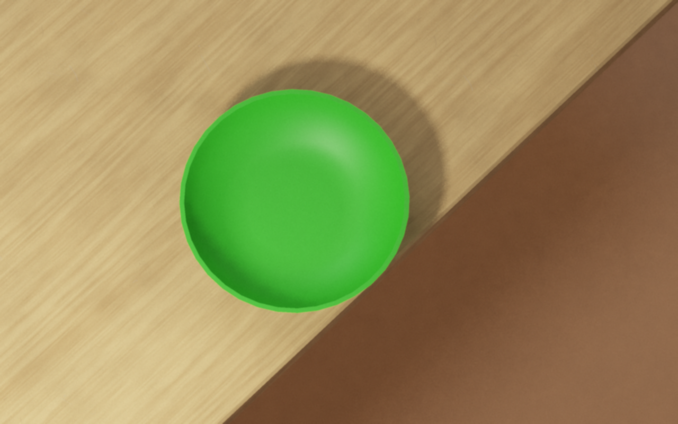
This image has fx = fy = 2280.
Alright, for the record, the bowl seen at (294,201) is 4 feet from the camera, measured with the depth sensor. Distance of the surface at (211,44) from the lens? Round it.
The camera is 4 feet from the surface at (211,44).
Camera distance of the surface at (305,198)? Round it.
It's 4 feet away.
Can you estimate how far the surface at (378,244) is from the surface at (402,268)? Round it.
2 feet
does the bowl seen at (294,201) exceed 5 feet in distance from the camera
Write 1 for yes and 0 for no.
0
